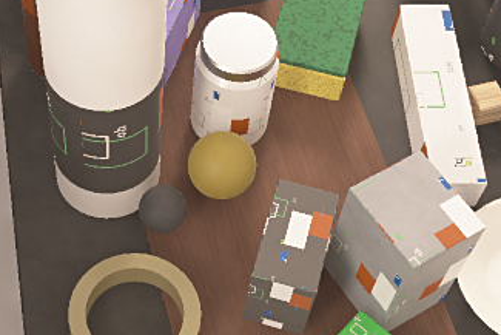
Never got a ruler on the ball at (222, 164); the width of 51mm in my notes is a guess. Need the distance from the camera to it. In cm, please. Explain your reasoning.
Real size ≈ 5.4 cm
Edges: (188, 165), (255, 165)
Size in the image = 255 - 188 = 67 px
Focal length ≈ 1050 px
Distance = focal length * real size / size in the image = 1050 * 5.4 / 67 = 84.6 cm
